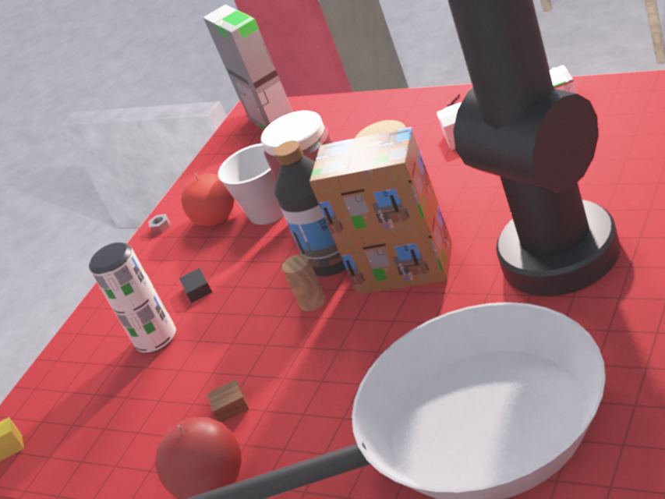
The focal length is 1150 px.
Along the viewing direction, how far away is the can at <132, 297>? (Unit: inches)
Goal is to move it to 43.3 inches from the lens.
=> approximately 51.7 inches
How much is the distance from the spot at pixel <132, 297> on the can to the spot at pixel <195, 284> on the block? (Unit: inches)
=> approximately 4.7 inches
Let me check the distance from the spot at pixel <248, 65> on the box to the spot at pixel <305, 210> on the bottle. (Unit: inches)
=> approximately 14.8 inches
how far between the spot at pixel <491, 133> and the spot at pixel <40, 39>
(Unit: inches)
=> approximately 154 inches
